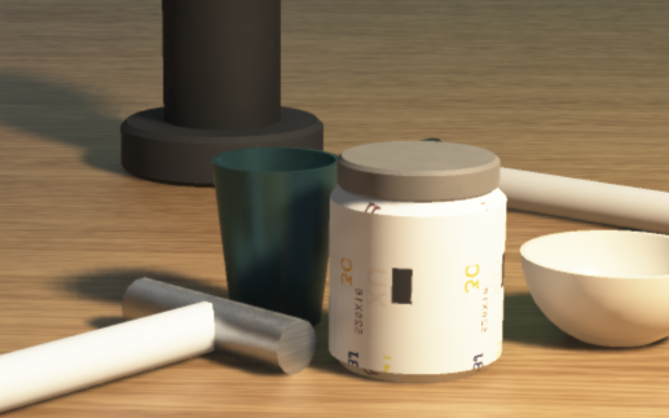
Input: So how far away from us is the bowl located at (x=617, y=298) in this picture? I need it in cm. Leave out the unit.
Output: 96.6
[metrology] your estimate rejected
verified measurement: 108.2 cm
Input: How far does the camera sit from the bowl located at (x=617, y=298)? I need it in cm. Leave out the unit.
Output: 108.2
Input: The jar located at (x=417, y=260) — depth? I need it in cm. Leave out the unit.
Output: 102.9
